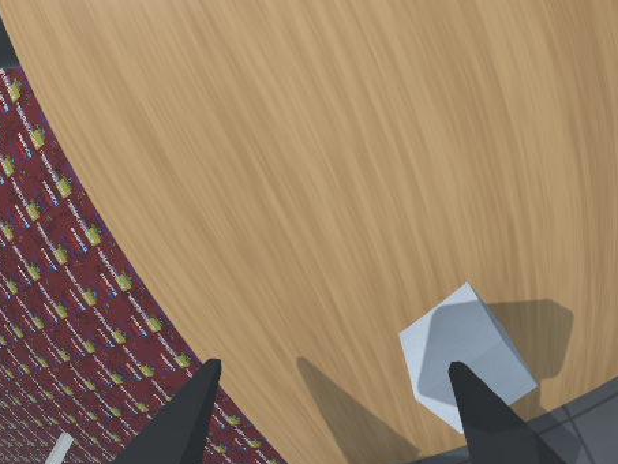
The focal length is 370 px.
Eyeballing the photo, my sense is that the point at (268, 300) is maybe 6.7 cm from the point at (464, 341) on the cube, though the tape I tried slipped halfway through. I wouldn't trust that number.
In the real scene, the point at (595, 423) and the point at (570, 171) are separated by 15 cm, point to point.
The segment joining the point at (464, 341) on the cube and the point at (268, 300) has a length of 7.5 cm.
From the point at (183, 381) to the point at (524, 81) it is 117.3 cm.
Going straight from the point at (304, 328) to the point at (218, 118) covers 8.7 cm.
